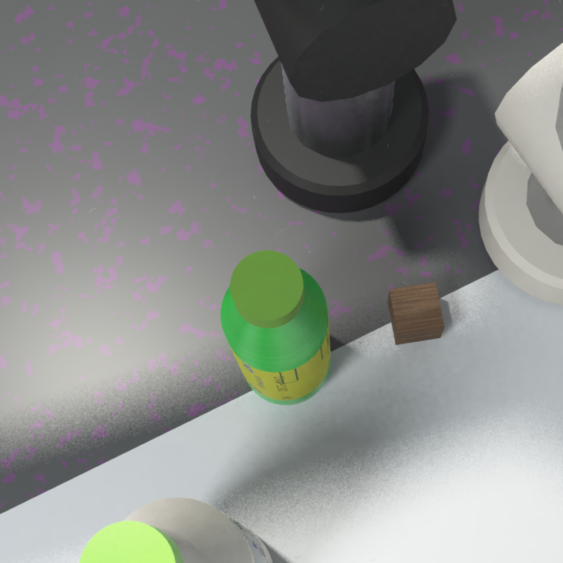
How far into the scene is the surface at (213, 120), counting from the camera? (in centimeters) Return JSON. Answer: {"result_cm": 61}
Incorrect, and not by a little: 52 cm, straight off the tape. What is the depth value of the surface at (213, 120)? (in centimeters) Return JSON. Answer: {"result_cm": 52}
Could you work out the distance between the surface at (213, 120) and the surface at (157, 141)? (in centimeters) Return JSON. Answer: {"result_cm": 3}
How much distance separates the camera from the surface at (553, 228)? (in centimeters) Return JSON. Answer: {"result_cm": 45}
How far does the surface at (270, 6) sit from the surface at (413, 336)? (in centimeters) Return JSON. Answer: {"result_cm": 17}
